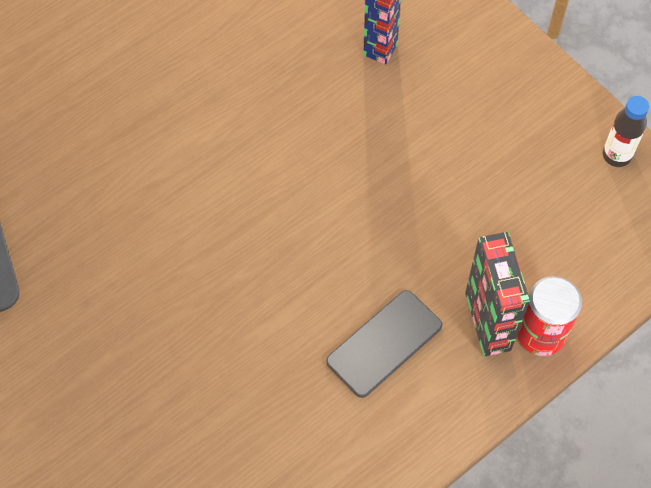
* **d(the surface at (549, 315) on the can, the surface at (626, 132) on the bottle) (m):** 0.31
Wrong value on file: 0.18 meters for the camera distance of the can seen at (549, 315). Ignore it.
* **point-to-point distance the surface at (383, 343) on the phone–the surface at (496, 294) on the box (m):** 0.21
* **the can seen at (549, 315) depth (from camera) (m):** 1.48
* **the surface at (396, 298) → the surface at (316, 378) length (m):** 0.16
